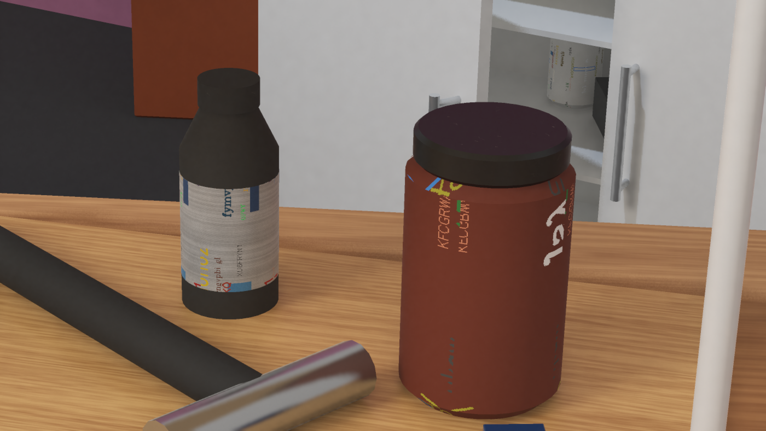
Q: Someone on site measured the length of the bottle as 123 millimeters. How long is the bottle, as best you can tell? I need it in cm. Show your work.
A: Real size ≈ 12.3 cm (your figure)
There's nothing to calculate: the length is 12.3 cm.
